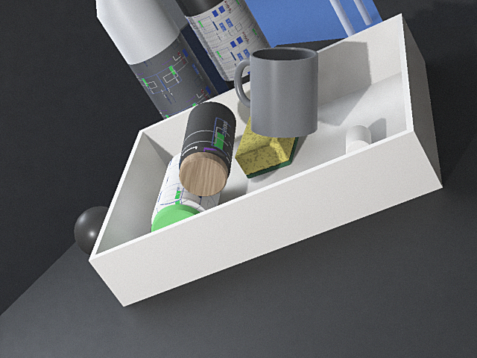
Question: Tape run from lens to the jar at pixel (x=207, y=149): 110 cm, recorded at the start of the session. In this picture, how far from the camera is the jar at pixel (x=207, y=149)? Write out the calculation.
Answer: Distance = 110.0 cm, as given
There's nothing to calculate: the depth is 110.0 cm.
